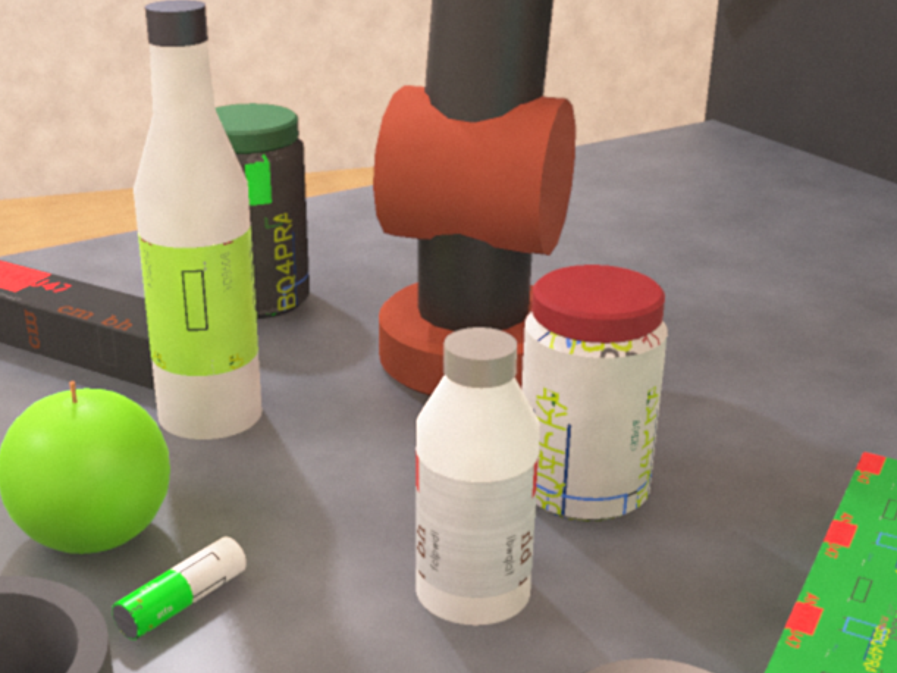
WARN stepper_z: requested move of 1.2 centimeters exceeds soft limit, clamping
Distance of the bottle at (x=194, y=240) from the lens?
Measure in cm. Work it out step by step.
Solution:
Physical size ≈ 5.8 cm
Opposite edges: (137, 223), (249, 215)
Apparent size = √((249 − 137)² + (223 − 215)²) = 112 px
Focal length ≈ 1240 px
Distance from the camera = focal length × physical size ÷ apparent size = 1240 × 5.8 ÷ 112 = 64.2 cm
